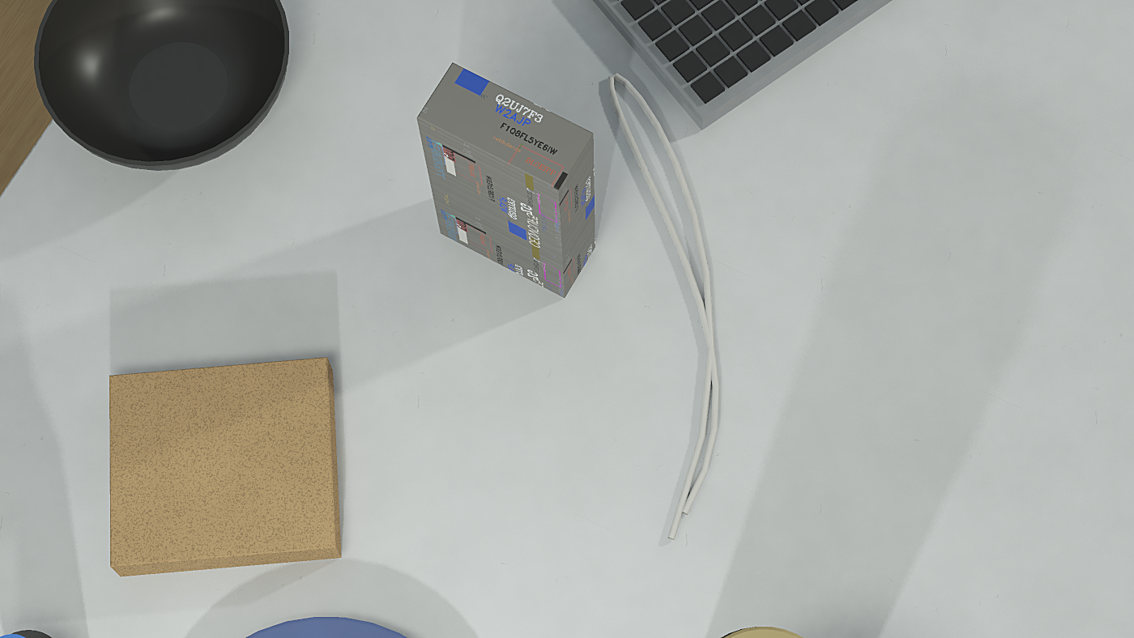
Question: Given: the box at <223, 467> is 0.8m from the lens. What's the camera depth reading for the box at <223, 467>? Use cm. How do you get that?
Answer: Depth ≈ 80.0 cm (given)
So the depth is 80.0 cm.
